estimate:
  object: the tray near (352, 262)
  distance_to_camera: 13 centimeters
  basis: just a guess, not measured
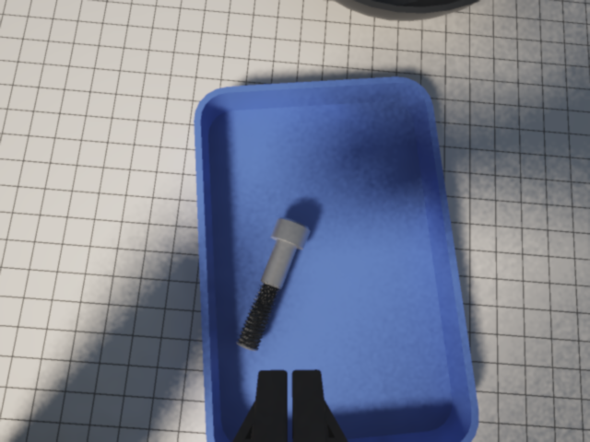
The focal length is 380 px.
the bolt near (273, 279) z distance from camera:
15.9 centimeters
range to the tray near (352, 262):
17.4 centimeters
